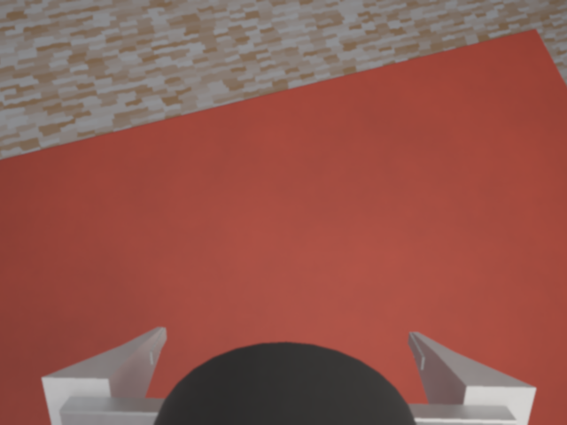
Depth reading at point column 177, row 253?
roughly 253 millimetres
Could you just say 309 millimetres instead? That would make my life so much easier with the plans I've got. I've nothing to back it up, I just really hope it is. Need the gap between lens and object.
roughly 253 millimetres
